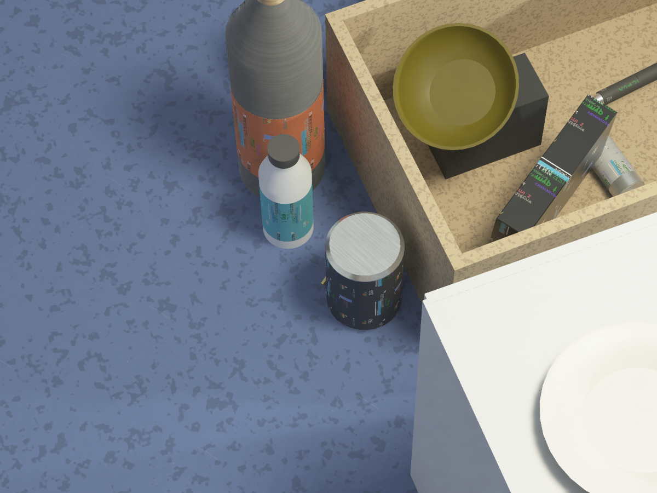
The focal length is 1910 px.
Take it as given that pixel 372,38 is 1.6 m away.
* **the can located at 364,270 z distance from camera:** 1.51 m.
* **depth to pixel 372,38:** 1.6 m.
